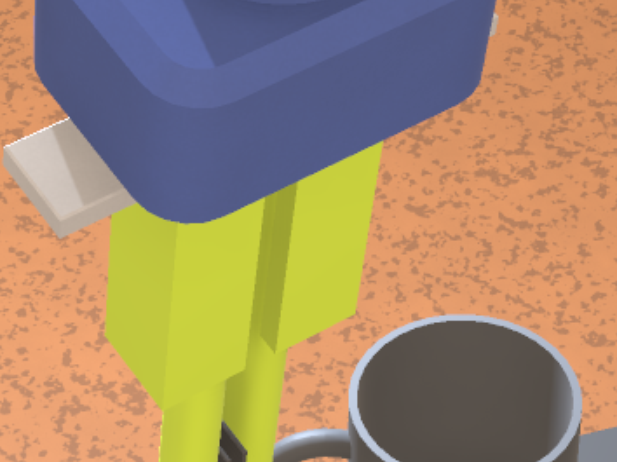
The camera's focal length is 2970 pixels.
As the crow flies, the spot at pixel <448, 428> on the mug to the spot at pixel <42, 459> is 889 millimetres.
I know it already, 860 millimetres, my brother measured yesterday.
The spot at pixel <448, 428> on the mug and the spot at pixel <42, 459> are 860 millimetres apart.
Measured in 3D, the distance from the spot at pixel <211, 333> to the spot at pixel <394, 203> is 1493 millimetres.
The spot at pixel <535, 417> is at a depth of 1037 millimetres.
